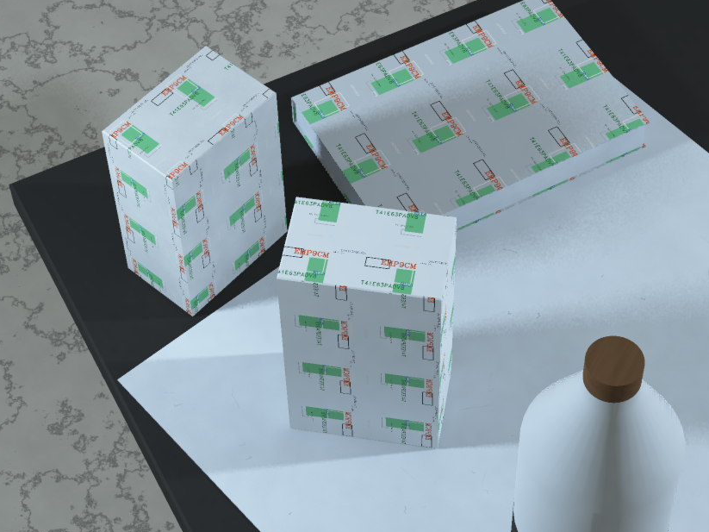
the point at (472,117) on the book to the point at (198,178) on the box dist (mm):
253
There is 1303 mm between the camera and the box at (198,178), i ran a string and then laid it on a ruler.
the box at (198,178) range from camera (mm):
1303
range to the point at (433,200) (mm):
1421
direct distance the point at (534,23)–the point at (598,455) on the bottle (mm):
564
